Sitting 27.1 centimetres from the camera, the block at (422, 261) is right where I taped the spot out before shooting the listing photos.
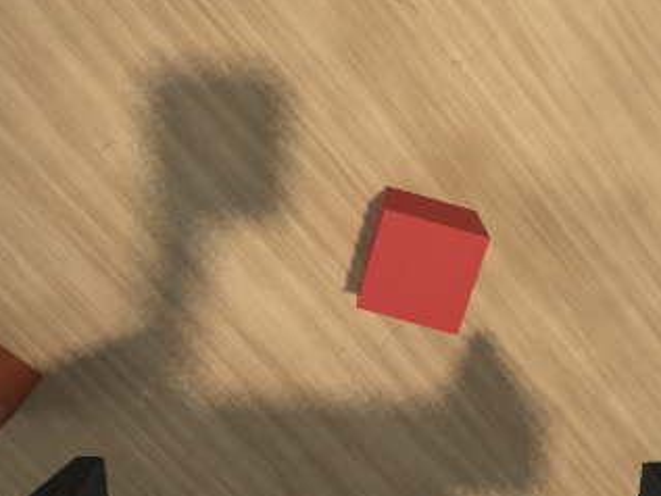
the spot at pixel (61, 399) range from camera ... 37.3 centimetres
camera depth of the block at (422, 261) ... 27.1 centimetres
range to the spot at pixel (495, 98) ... 29.2 centimetres
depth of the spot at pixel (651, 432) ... 34 centimetres
